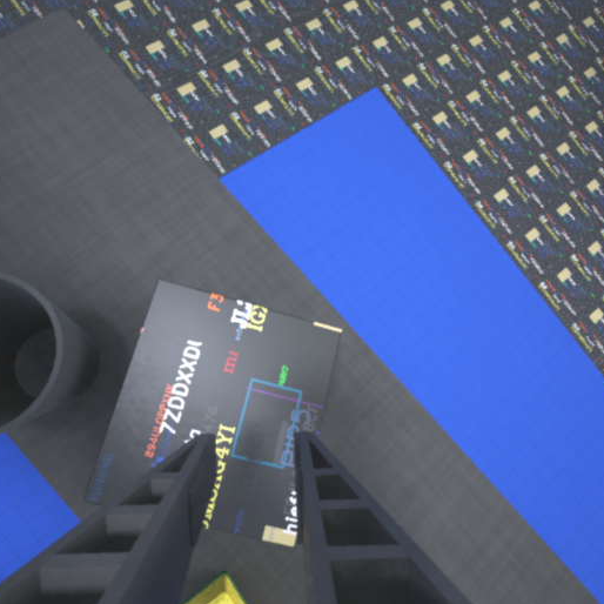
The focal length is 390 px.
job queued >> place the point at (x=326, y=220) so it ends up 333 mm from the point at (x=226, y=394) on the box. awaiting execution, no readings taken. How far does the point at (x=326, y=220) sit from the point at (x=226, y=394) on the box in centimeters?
19.3
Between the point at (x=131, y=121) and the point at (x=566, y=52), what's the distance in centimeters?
213.1
